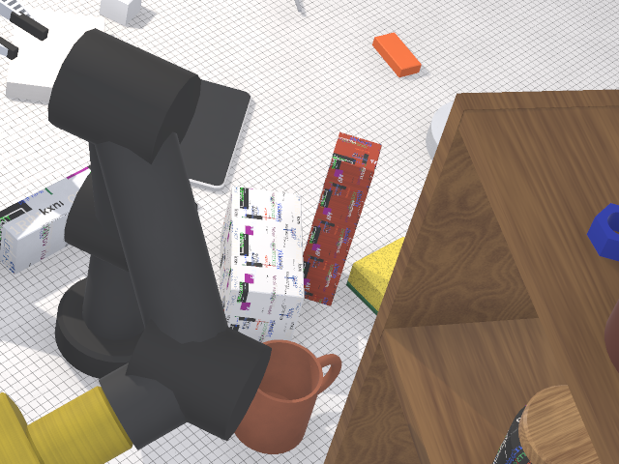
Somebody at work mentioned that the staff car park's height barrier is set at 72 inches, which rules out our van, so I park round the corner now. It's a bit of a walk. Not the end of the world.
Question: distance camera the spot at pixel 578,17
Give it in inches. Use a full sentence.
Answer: The z-distance from the camera to the spot at pixel 578,17 is 78.3 inches.

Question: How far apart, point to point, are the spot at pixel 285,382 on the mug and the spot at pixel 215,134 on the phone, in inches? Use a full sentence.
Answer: Measured point to point, the spot at pixel 285,382 on the mug and the spot at pixel 215,134 on the phone are 13.4 inches apart.

